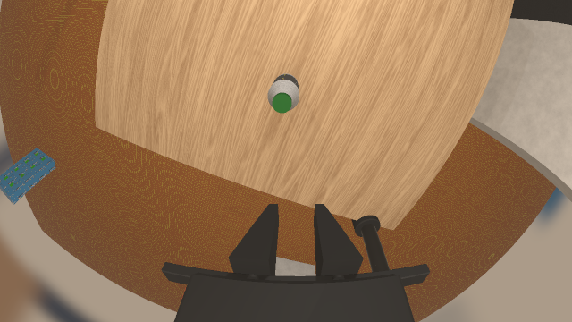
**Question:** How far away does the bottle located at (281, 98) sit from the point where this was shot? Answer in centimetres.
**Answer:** 31.4

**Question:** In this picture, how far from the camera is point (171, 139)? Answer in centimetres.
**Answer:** 54.7

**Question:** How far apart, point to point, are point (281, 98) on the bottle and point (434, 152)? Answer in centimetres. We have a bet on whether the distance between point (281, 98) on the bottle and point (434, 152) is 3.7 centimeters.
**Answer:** 50.2

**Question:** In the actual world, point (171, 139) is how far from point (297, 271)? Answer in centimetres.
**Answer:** 173.2

